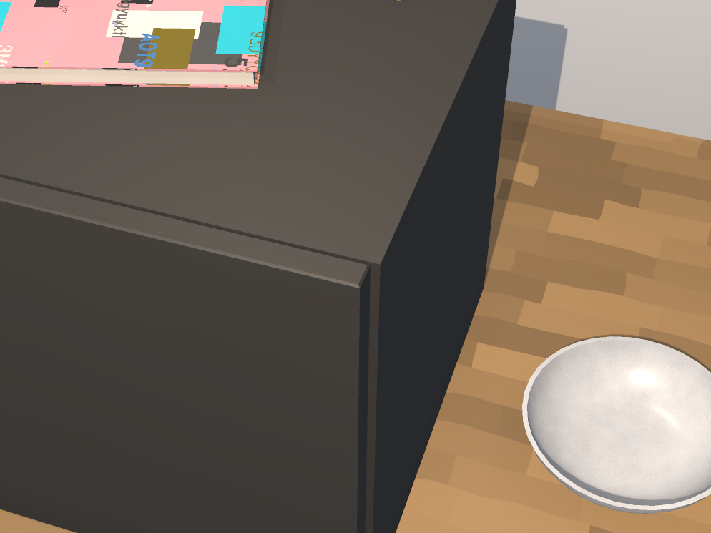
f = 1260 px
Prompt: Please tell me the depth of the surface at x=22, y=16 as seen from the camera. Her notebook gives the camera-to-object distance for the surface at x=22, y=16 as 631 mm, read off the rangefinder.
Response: 631 mm

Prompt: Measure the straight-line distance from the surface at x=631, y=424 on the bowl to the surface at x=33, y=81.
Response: Approx. 431 mm

